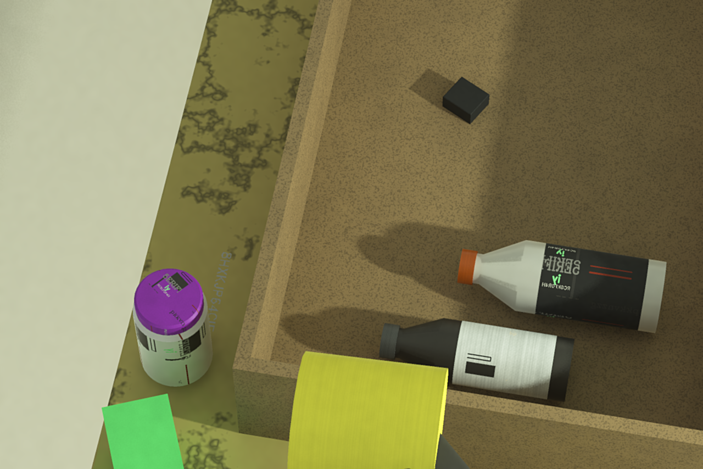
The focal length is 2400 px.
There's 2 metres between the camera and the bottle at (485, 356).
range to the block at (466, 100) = 2.2 metres.
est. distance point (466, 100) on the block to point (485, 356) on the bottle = 0.3 metres.
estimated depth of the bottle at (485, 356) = 2 metres.
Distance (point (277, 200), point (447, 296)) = 0.2 metres.
